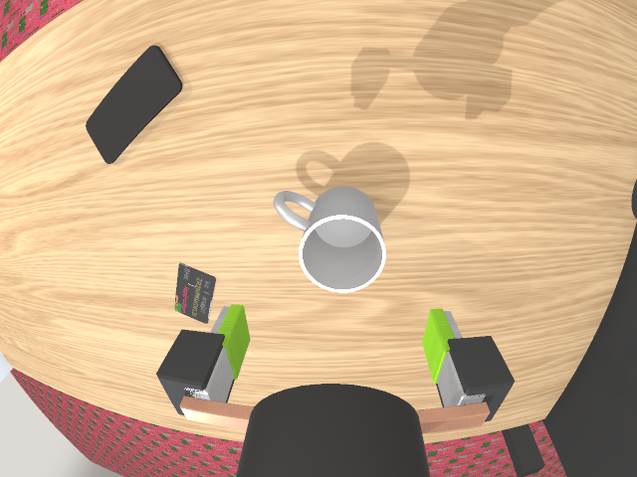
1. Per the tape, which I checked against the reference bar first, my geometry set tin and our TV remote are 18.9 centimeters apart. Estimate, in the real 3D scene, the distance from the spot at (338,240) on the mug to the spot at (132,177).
26.2 centimeters
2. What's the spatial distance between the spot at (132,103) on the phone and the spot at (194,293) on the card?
25.1 centimeters
